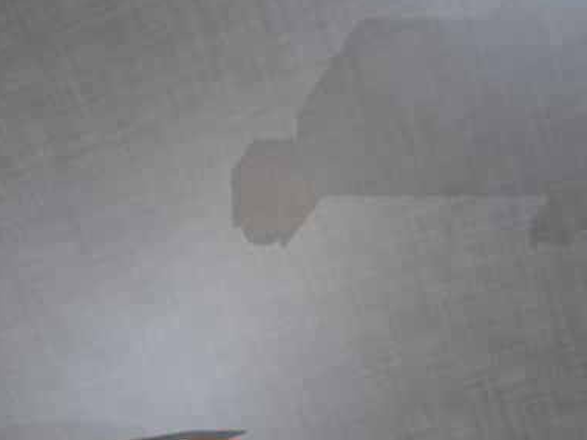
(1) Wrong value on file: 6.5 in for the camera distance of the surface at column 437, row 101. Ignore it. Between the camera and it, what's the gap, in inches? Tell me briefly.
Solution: The distance from the camera to the surface at column 437, row 101 is 7.9 in.
